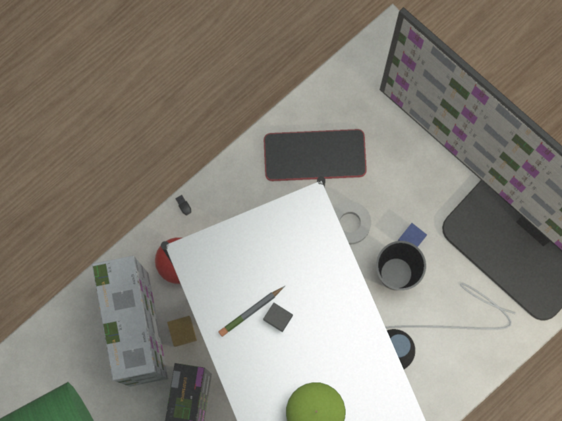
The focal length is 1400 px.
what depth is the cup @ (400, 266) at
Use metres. Its depth is about 2.12 meters.
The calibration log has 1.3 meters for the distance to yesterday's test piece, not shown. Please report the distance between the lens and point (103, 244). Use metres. 2.94 meters, roughly.
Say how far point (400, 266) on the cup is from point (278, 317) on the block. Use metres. About 0.6 meters apart.
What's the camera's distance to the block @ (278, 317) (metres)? That's 1.55 meters.
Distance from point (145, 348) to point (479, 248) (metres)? 0.55 meters or so.
